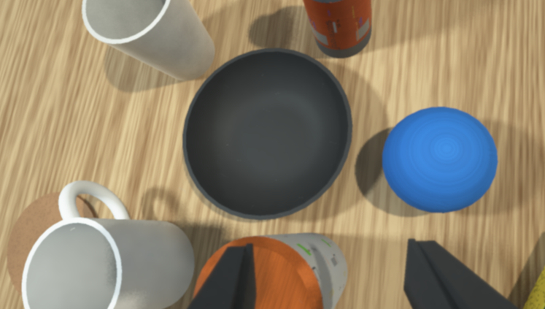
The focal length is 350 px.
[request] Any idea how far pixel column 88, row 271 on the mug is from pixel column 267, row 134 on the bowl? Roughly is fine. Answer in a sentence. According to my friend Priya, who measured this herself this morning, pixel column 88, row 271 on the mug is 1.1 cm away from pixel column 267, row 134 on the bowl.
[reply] Roughly 17 cm. The 1.1 cm figure must have the wrong number or unit.
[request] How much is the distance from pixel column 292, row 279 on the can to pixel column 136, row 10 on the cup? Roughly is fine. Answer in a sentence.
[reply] They're about 26 cm apart.
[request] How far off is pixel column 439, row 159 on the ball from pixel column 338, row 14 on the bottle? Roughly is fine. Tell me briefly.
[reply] Around 11 cm.
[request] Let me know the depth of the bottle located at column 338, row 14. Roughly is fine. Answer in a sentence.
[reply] It's about 23 cm away.
